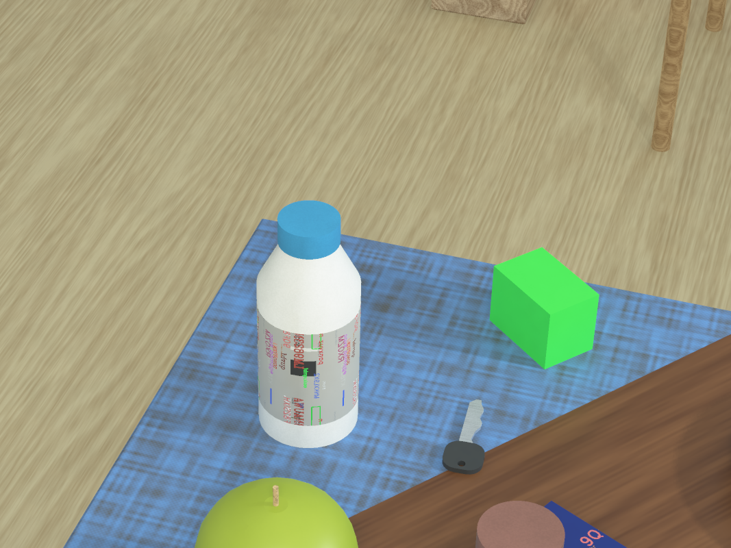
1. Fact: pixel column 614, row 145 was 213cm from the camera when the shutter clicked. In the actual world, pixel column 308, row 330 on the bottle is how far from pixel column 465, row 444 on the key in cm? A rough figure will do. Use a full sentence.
In the real scene, pixel column 308, row 330 on the bottle and pixel column 465, row 444 on the key are separated by 8cm, point to point.
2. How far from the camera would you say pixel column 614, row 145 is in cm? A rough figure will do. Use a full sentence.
In camera coordinates, pixel column 614, row 145 has a depth of 213cm.
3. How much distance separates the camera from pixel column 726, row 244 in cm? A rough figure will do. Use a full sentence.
The depth of pixel column 726, row 244 is 198cm.
